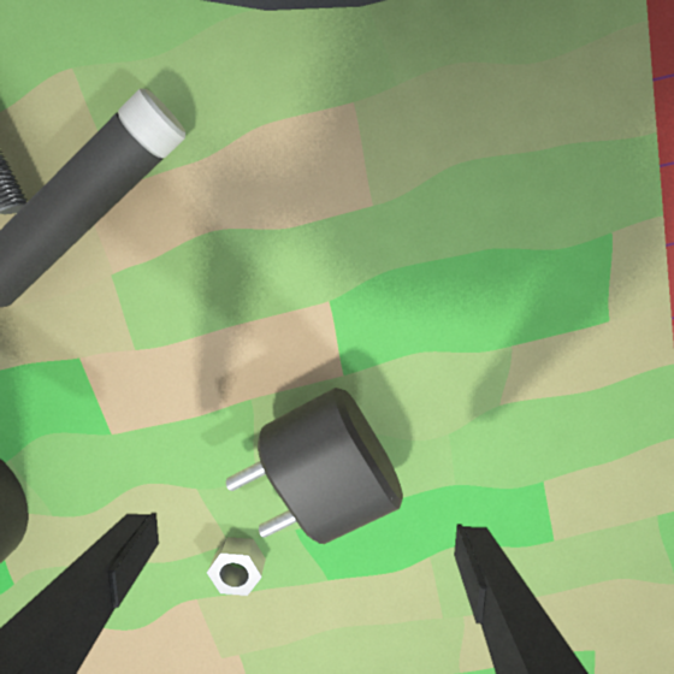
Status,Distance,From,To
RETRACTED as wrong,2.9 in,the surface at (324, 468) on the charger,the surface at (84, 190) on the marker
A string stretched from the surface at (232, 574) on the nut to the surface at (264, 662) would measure 1.7 in.
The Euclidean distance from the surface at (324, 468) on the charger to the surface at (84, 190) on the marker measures 3.8 in.
